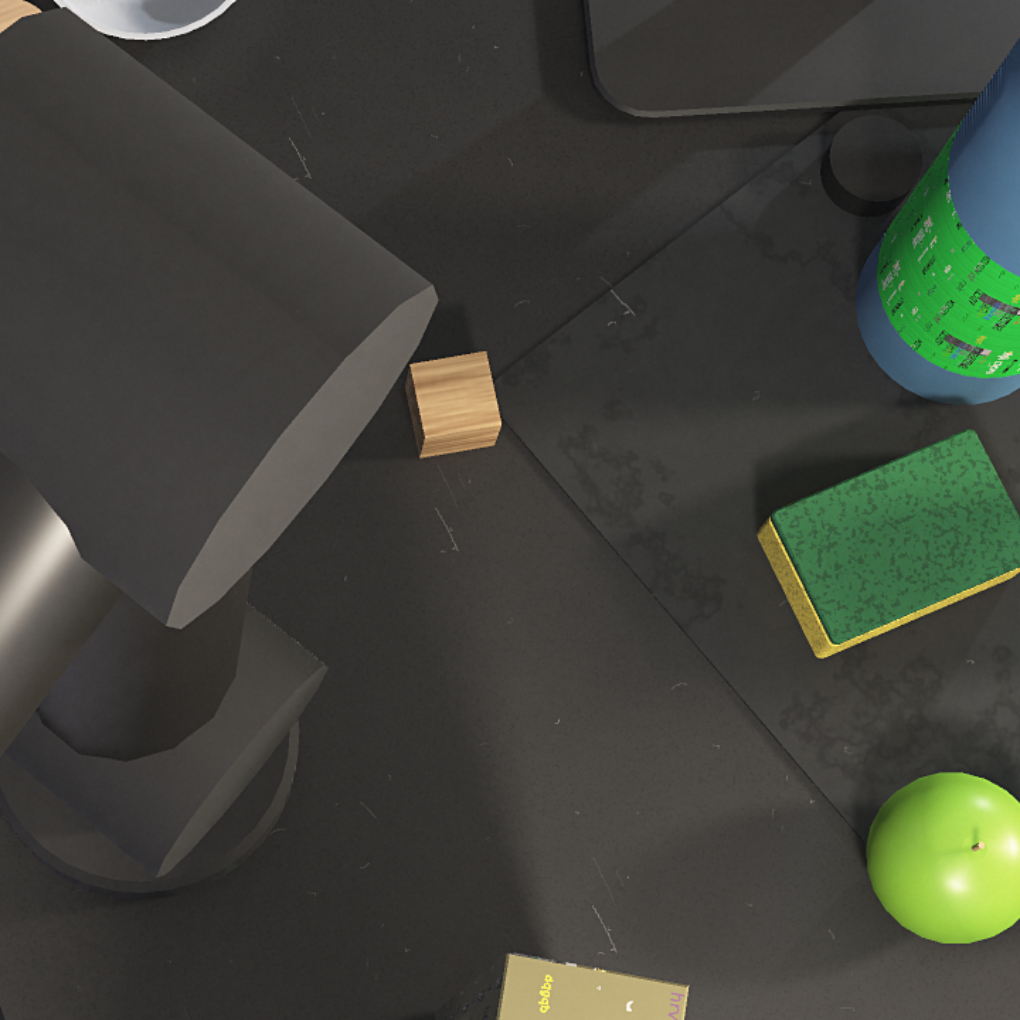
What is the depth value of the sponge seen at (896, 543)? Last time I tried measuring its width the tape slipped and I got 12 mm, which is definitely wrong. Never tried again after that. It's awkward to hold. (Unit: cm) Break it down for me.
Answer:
Actual size ≈ 6.3 cm
Edges: (866, 472), (926, 613)
Size in pixels = √((926 - 866)² + (613 - 472)²) = 153 px
Focal length ≈ 2660 px
Depth = focal length × actual size / size in pixels = 2660 × 6.3 / 153 = 109.5 cm
